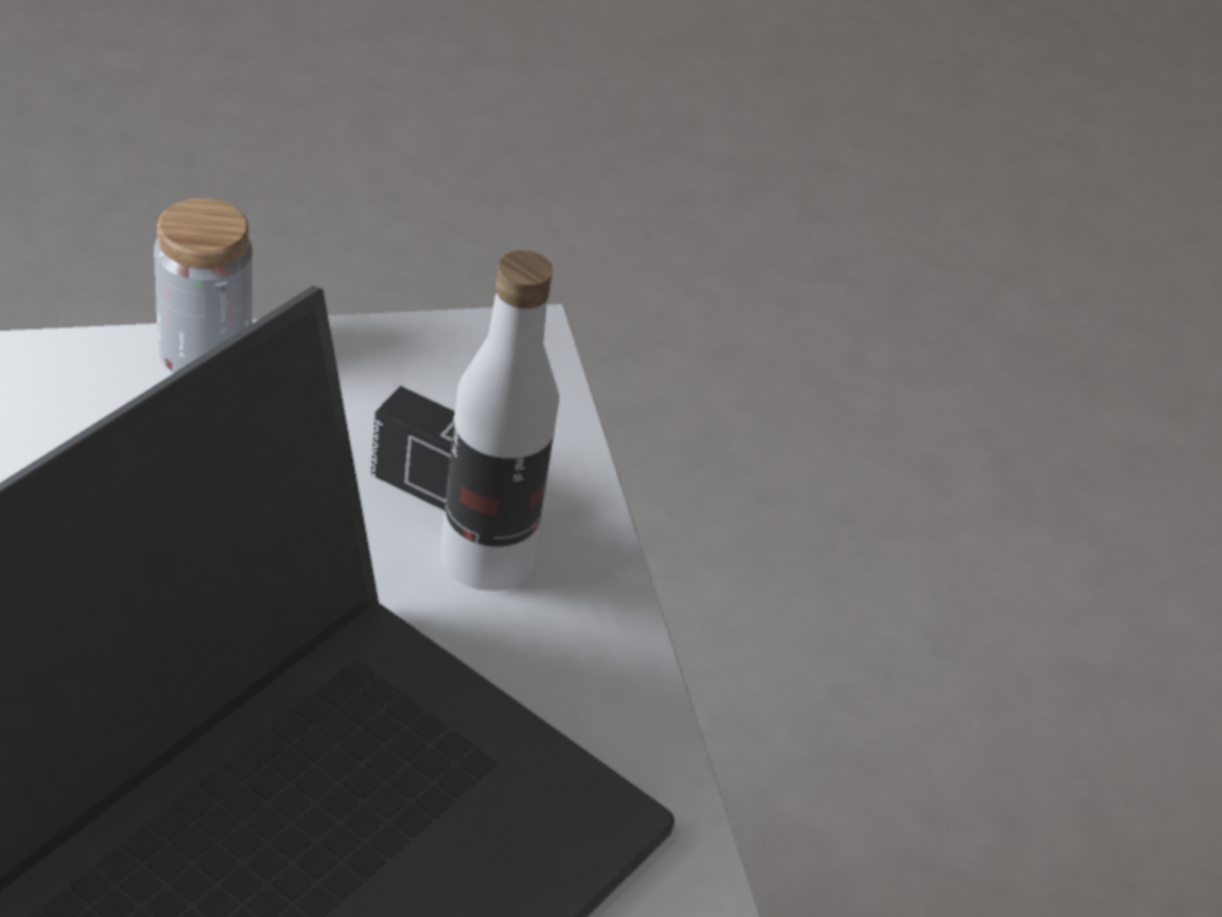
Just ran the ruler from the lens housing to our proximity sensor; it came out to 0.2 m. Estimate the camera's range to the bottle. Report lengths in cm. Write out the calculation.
Real size ≈ 5.8 cm
Edge pixels: (456, 413), (554, 427)
Size in pixels = √((554 - 456)² + (427 - 413)²) = 99 px
Focal length ≈ 1990 px
Distance from the camera = focal length × real size / size in pixels = 1990 × 5.8 / 99 = 116.6 cm
